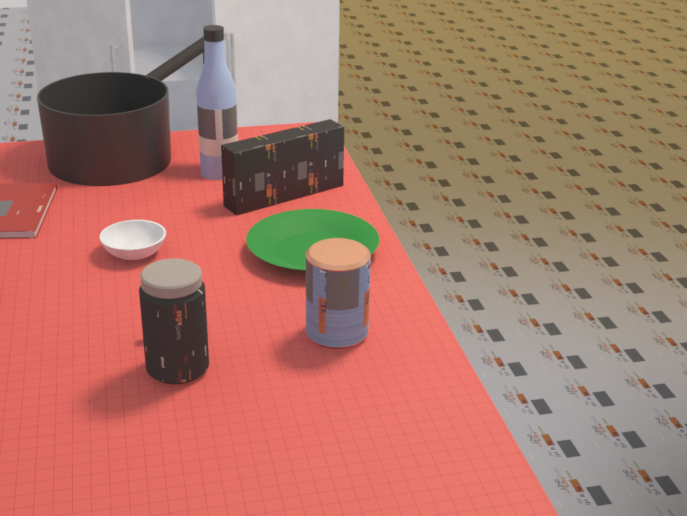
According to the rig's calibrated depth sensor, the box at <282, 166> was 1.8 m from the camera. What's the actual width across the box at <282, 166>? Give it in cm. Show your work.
Depth = 180.0 cm (your figure)
Endpoints: (275, 131), (291, 199)
Apparent span = √((291 − 275)² + (199 − 131)²) = 70 px
Focal length ≈ 1050 px
True span = depth × apparent span ÷ focal length = 180.0 × 70 ÷ 1050 = 12.0 cm
